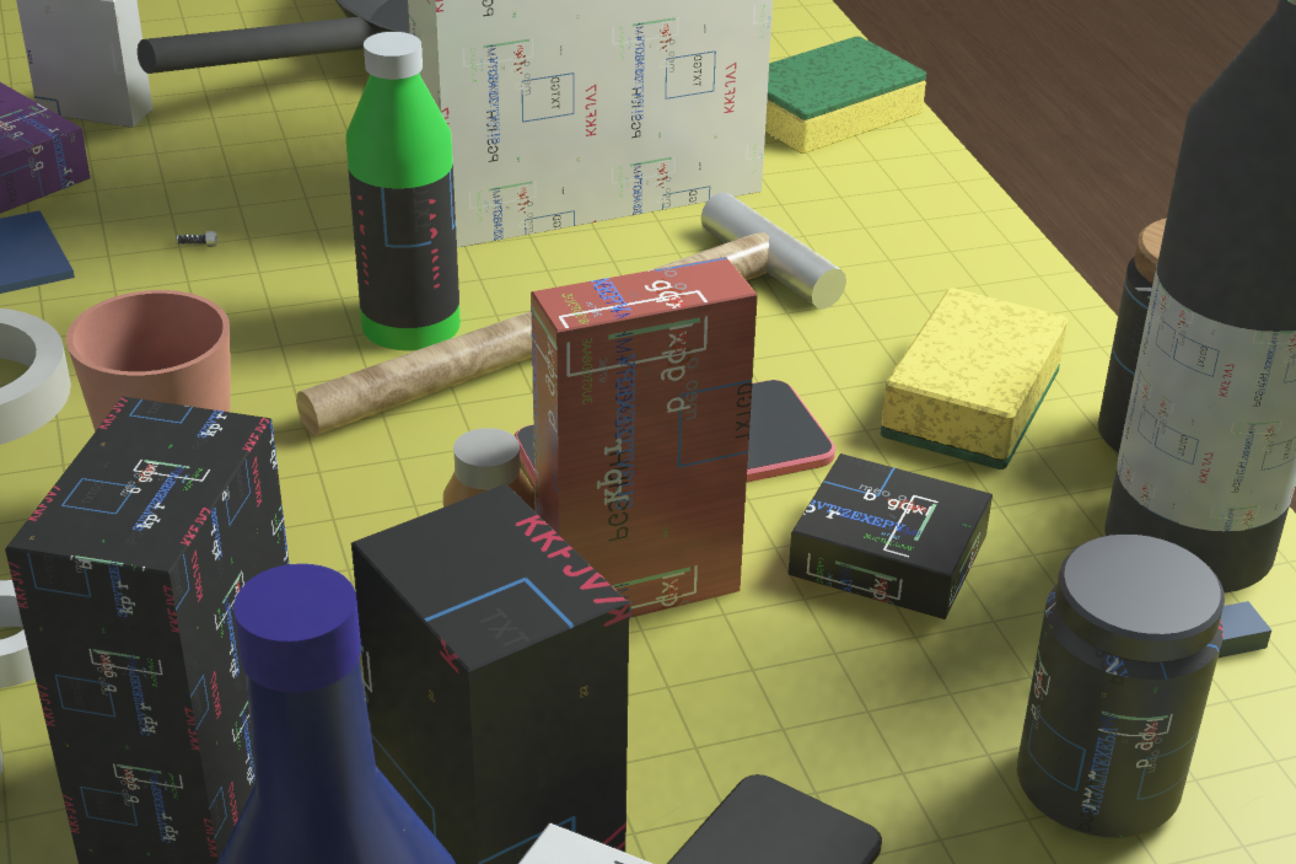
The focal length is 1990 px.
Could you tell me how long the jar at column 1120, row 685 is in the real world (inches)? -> 5.1
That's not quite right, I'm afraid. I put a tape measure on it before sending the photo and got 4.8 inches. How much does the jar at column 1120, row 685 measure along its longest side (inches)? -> 4.8
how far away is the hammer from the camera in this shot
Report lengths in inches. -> 41.1
